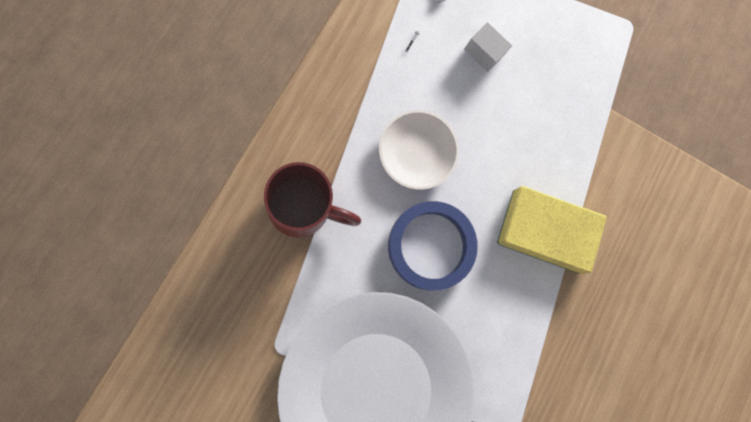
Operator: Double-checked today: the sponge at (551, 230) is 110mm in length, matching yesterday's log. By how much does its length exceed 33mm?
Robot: 77mm
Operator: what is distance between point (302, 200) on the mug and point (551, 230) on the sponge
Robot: 282mm
